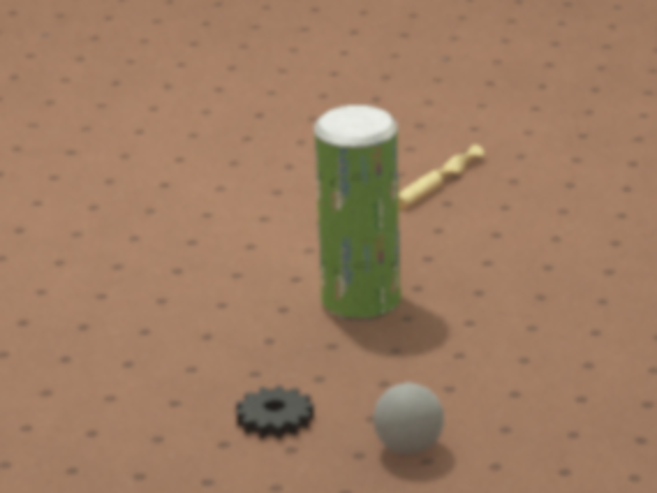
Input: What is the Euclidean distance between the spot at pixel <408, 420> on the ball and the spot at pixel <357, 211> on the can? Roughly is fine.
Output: 0.2 meters
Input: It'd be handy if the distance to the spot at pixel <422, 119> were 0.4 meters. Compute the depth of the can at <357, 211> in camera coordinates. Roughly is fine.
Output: 1.6 meters
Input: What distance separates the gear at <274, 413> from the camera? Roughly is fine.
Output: 1.5 meters
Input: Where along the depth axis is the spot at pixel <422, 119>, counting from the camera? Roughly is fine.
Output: 1.9 meters
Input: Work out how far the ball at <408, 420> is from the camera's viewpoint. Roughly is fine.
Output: 1.5 meters
